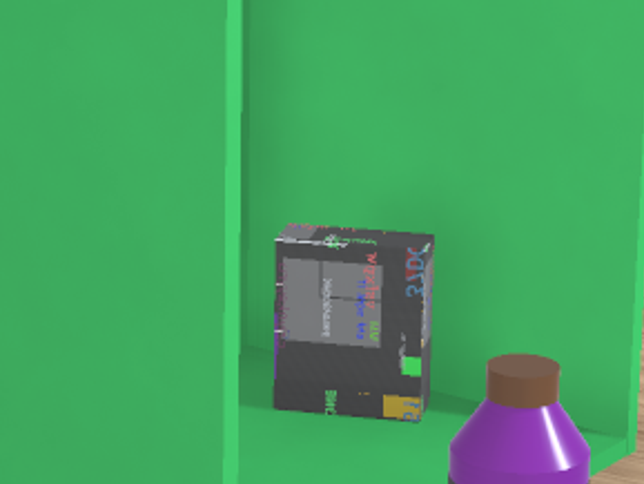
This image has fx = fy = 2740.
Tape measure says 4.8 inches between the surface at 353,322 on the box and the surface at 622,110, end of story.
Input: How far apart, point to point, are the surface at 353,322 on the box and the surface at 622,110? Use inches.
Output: 4.8 inches
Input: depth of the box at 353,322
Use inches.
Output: 38.1 inches
